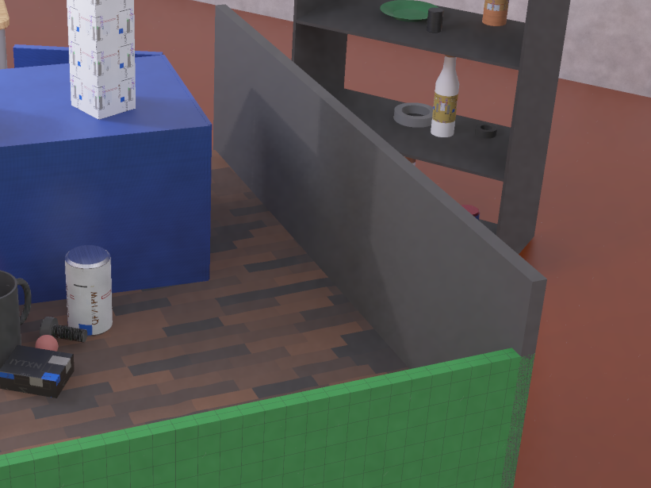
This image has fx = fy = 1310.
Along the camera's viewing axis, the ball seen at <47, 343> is 1.86 m out.
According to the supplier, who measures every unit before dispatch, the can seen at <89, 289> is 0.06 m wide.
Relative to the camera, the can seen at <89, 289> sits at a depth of 1.76 m.
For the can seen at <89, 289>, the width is 0.06 m.
